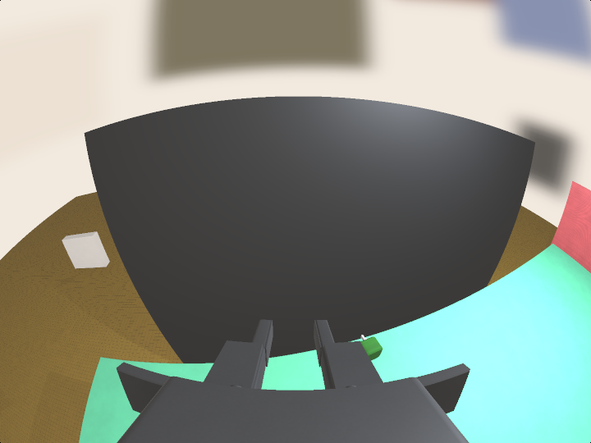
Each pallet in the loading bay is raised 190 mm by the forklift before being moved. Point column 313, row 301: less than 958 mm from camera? Yes.
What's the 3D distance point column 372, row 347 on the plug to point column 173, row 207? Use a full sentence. From point column 372, row 347 on the plug to point column 173, row 207 it is 588 mm.
